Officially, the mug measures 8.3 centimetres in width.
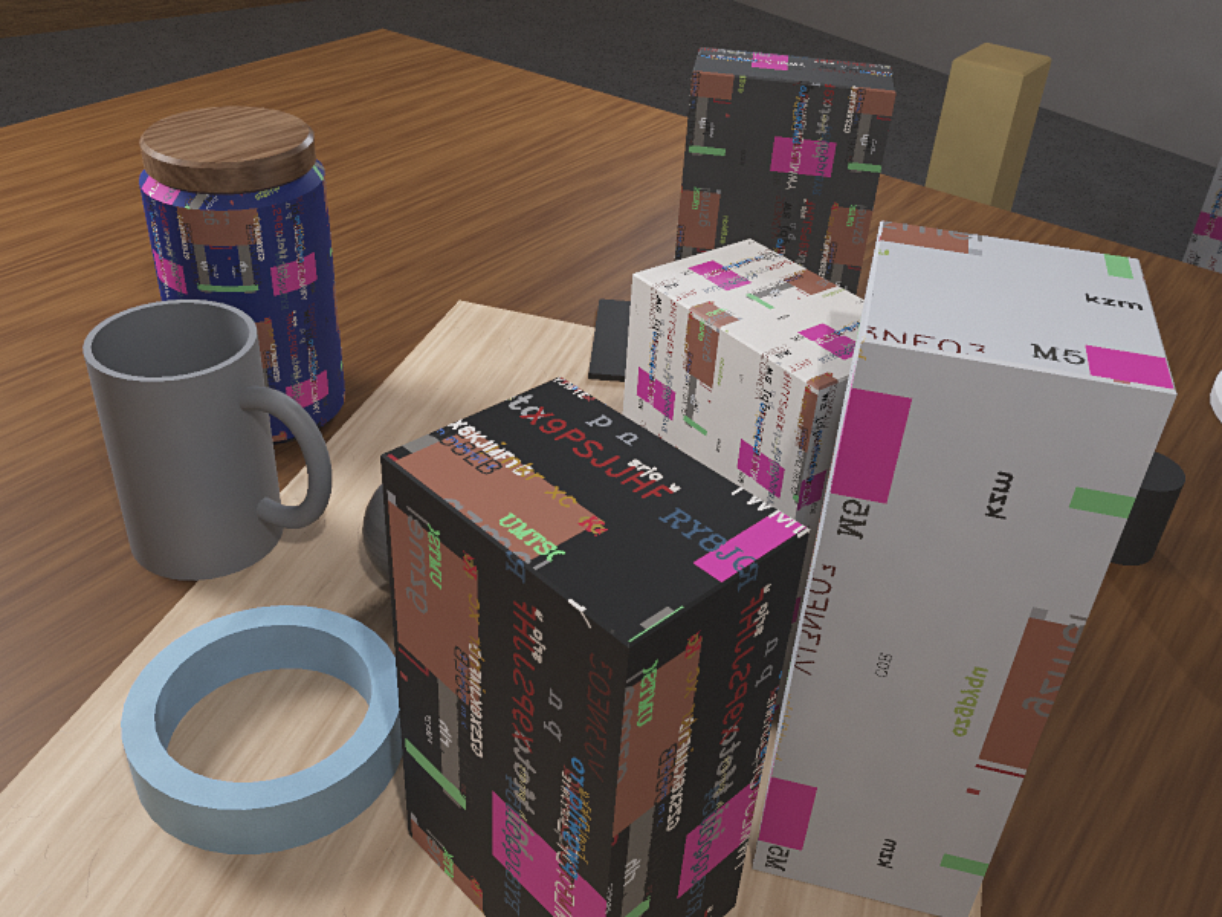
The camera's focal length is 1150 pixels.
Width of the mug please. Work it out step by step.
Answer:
Physical span = 8.3 cm (given)
No estimate is needed, so the answer is 8.3 cm.
